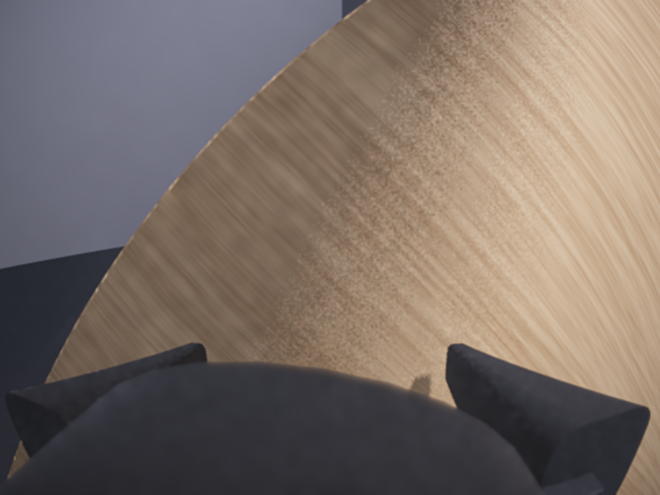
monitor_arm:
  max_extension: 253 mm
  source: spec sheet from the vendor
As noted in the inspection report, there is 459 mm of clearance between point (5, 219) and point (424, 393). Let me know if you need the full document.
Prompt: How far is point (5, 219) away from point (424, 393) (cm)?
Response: 45.9cm

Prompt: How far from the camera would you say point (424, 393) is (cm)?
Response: about 10.9cm

